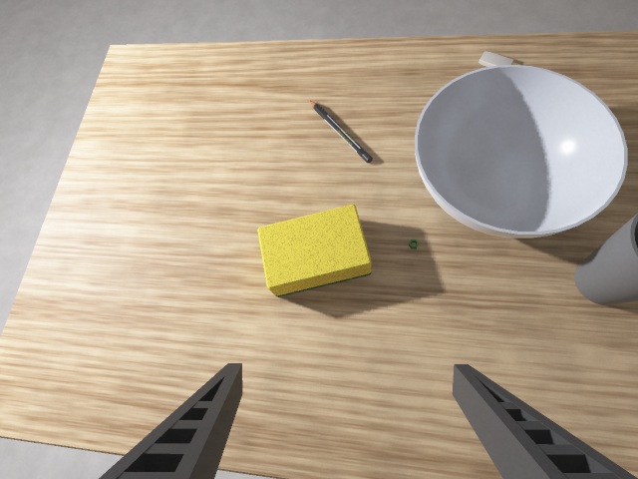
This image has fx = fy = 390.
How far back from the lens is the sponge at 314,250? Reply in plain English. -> The sponge at 314,250 has a depth from the camera of 40.9 centimetres.
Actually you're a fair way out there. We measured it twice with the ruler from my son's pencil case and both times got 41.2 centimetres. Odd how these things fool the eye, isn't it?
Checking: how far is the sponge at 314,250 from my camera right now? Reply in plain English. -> The camera is separated from the sponge at 314,250 by 41.2 centimetres.
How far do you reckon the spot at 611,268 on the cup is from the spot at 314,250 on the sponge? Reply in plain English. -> Going straight from the spot at 611,268 on the cup to the spot at 314,250 on the sponge covers 27 centimetres.
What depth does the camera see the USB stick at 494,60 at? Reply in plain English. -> The USB stick at 494,60 sits 51.3 centimetres from the camera.
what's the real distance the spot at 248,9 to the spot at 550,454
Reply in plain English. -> A straight line from the spot at 248,9 to the spot at 550,454 would be 175.9 centimetres long.
